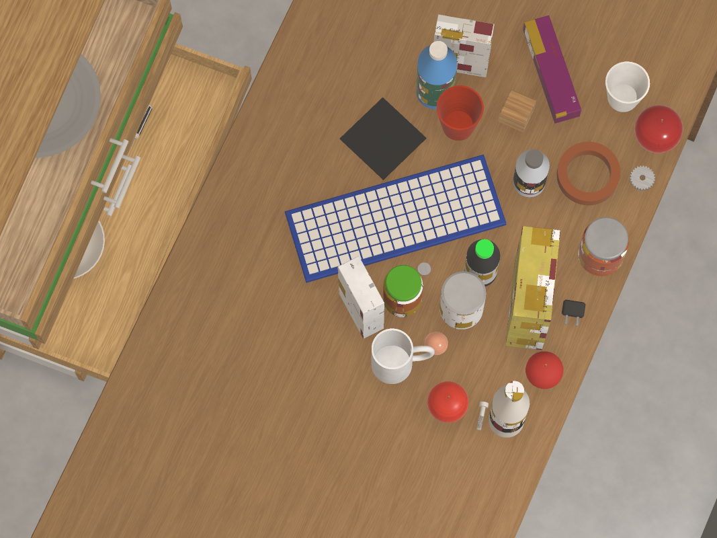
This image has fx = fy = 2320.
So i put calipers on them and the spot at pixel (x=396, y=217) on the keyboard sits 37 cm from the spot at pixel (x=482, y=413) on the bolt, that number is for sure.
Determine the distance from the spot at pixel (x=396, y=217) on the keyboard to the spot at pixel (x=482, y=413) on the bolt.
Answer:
37 cm
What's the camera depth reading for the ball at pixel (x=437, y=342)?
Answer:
387 cm
